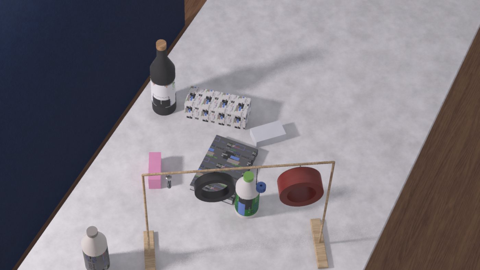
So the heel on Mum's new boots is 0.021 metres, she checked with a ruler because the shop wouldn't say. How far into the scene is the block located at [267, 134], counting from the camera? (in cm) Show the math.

Real size: about 10.3 cm
Edges: (252, 138), (283, 129)
Size in the image = sqrt((283 - 252)^2 + (138 - 129)^2) = 32 px
Focal length: about 1030 px
Distance = focal length * real size / size in the image = 1030 * 10.3 / 32 = 331.5 cm
